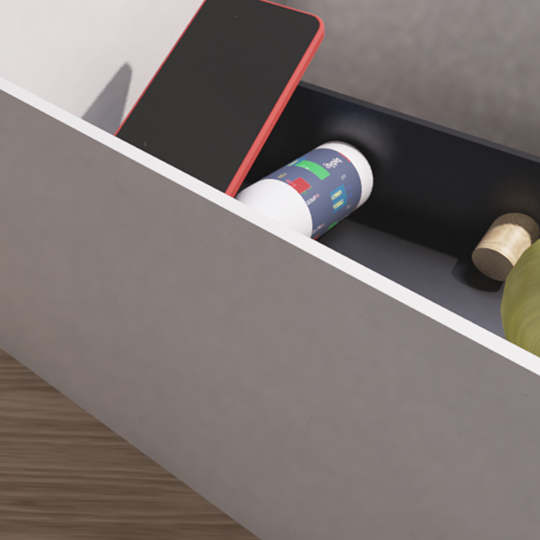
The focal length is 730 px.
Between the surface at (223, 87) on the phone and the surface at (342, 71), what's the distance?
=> 20.7 centimetres
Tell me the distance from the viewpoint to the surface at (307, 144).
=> 46.6 centimetres
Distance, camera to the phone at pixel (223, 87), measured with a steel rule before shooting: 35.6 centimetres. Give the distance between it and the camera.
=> 35.6 centimetres
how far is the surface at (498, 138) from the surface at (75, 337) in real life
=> 31.1 centimetres
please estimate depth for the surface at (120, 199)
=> 25 centimetres
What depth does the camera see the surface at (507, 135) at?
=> 48.7 centimetres
